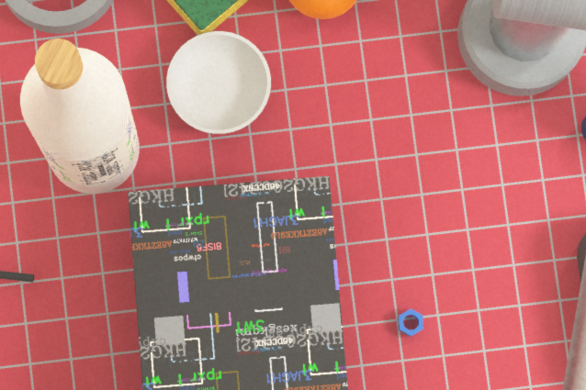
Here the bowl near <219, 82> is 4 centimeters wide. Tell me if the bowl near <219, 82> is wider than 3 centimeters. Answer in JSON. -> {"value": true}
